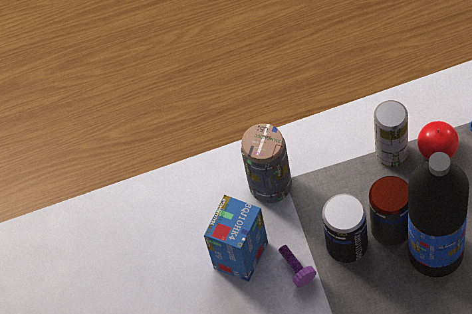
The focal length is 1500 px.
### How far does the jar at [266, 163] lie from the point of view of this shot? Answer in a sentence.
It's roughly 228 cm from the lens.

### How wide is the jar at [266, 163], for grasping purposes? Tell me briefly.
7 cm, roughly.

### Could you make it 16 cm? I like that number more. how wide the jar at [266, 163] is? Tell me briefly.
Close to 7 cm.

